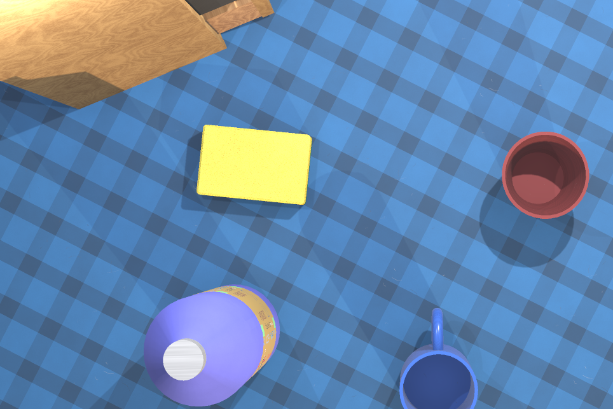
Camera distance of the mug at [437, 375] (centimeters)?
It's about 135.9 centimetres away.
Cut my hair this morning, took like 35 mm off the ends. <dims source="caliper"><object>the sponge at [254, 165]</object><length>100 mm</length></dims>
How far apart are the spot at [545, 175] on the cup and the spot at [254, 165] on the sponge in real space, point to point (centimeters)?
Straight line: 26.9 centimetres.
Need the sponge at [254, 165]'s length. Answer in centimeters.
10 centimetres end to end.
